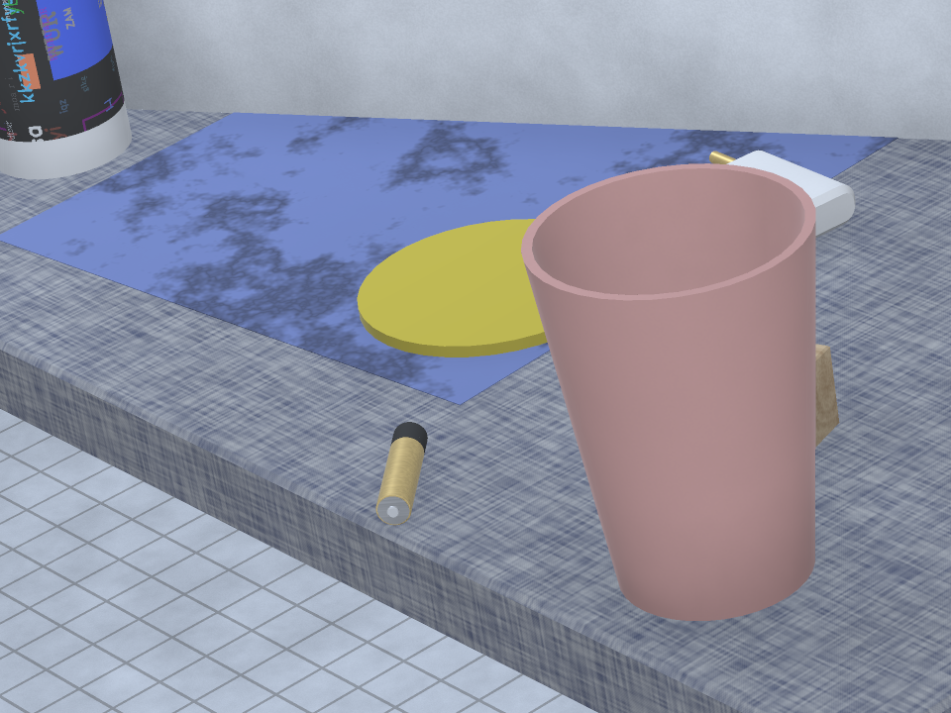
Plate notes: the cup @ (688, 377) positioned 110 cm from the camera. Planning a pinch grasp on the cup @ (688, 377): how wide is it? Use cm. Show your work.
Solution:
Depth ≈ 110.0 cm, as given
Opposite edges: (563, 392), (814, 392)
Size in pixels = 814 - 563 = 251 px
Focal length ≈ 3960 px
Real size = depth · size in pixels / focal length = 110.0 · 251 / 3960 = 7.0 cm
